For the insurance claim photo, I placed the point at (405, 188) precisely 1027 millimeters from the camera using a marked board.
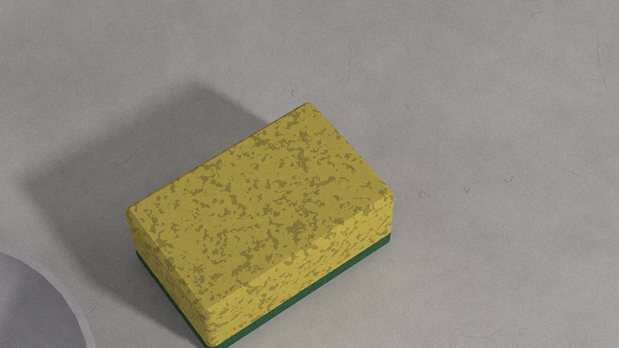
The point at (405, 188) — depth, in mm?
That's 1027 millimeters.
